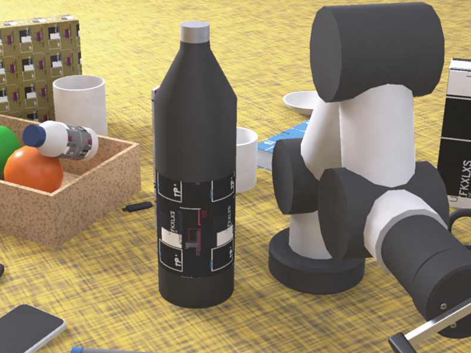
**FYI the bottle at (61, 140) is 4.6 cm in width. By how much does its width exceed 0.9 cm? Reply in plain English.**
Going by the figure you gave, it's 3.7 cm.

